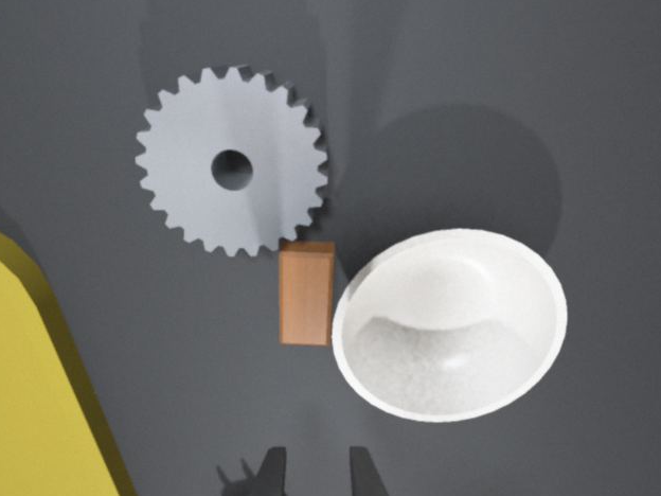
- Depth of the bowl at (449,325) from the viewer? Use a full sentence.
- The camera sees the bowl at (449,325) at a depth of 16.7 centimeters.
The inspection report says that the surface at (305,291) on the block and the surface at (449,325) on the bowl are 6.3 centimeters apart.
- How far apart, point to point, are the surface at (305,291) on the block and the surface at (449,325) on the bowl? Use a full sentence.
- In the real scene, the surface at (305,291) on the block and the surface at (449,325) on the bowl are separated by 6.3 centimeters, point to point.
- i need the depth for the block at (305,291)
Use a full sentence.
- The z-distance from the camera to the block at (305,291) is 16.7 centimeters.
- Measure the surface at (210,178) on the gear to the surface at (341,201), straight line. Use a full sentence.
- The surface at (210,178) on the gear and the surface at (341,201) are 5 centimeters apart.
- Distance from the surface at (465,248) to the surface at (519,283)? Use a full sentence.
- Measured in 3D, the distance from the surface at (519,283) to the surface at (465,248) is 2.5 centimeters.
